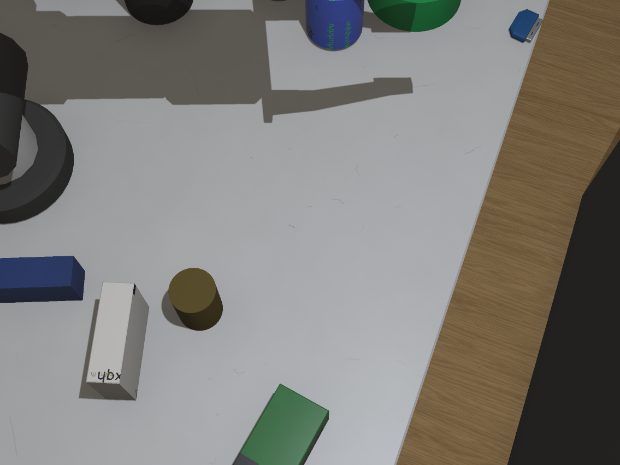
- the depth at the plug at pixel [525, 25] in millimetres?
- about 868 mm
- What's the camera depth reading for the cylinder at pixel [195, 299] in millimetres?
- about 708 mm
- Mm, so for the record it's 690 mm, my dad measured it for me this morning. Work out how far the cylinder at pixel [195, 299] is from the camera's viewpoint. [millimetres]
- 690 mm
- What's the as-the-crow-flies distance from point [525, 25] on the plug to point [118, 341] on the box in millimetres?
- about 515 mm
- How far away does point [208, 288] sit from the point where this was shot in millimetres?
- about 694 mm
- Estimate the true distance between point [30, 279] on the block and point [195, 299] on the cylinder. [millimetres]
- about 148 mm
